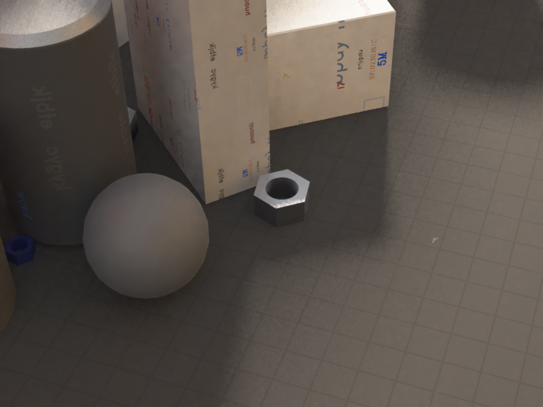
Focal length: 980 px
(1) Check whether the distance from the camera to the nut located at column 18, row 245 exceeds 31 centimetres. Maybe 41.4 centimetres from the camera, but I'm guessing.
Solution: Yes
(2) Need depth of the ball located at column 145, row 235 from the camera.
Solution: It's 41.5 centimetres away.
